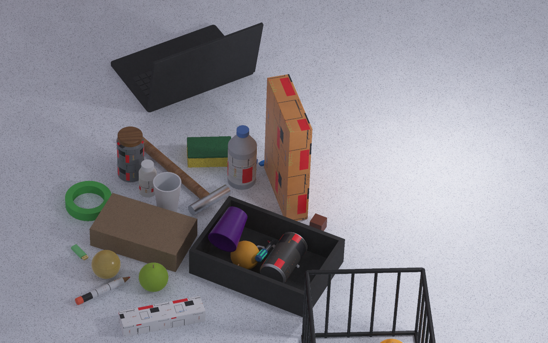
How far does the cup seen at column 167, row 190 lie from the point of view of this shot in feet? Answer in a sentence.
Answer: Measured from the camera, the cup seen at column 167, row 190 is 17.8 ft away.
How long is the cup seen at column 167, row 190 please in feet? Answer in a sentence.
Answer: The span of the cup seen at column 167, row 190 along its longest direction is 0.3 ft.
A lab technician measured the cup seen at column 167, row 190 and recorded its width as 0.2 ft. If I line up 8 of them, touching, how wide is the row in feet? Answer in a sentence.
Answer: That would be 1.6 ft.
